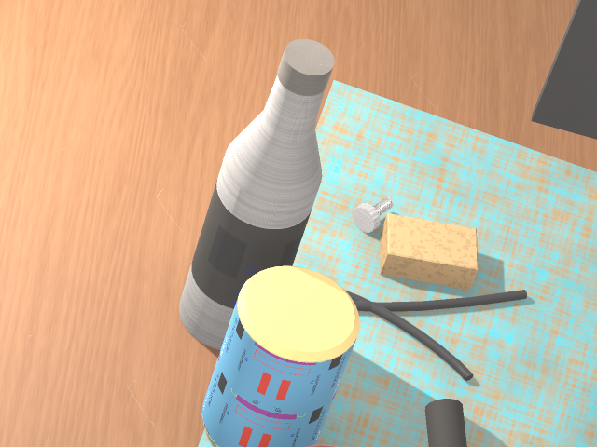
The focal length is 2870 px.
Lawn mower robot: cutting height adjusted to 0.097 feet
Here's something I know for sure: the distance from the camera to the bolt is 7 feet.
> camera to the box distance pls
7 feet
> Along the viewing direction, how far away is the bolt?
7 feet
